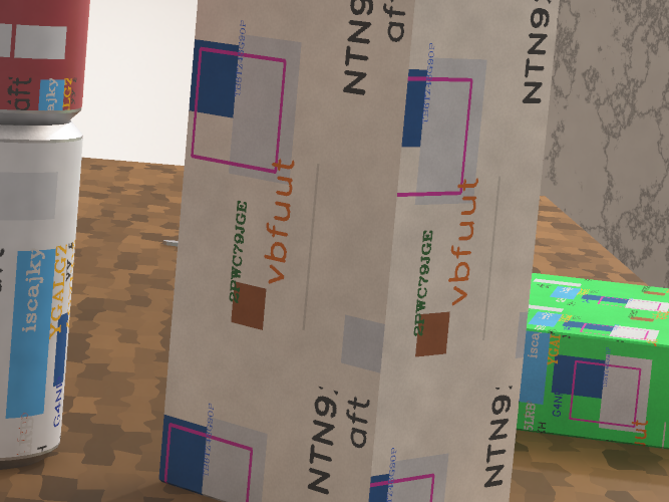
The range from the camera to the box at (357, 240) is 696 mm.
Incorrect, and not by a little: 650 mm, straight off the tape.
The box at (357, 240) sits 650 mm from the camera.
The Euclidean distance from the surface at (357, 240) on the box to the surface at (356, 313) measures 20 mm.
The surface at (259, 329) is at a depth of 677 mm.
